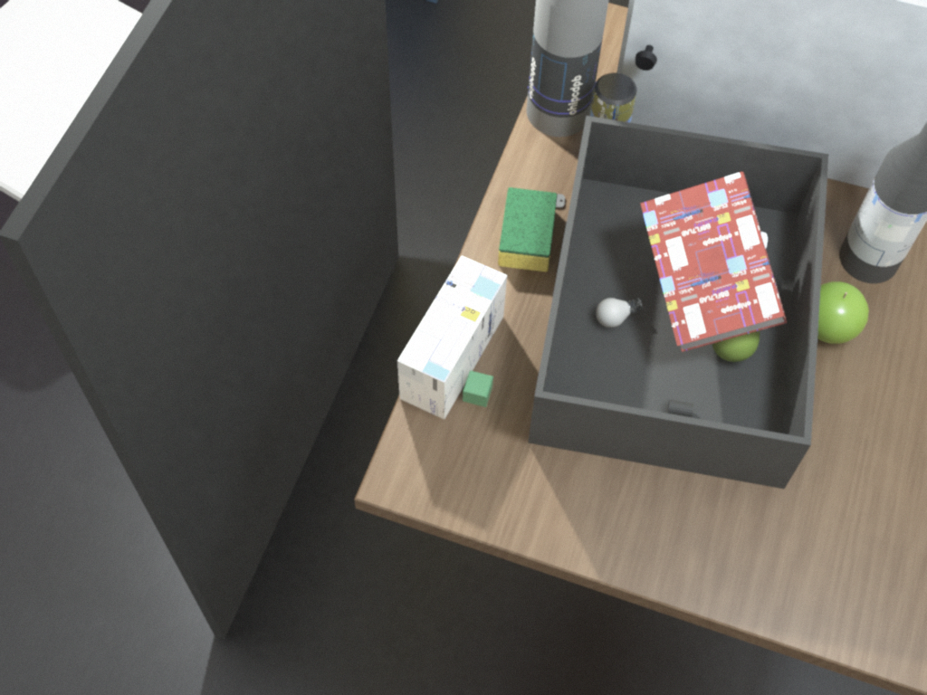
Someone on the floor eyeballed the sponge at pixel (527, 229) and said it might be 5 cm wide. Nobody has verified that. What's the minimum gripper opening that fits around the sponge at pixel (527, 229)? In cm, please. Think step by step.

Distance ≈ 157.7 cm
Endpoints: (502, 226), (553, 232)
Size in pixels = √((553 − 502)² + (232 − 226)²) = 51 px
Focal length ≈ 1260 px
True size = distance × size in pixels / focal length = 157.7 × 51 / 1260 = 6.4 cm
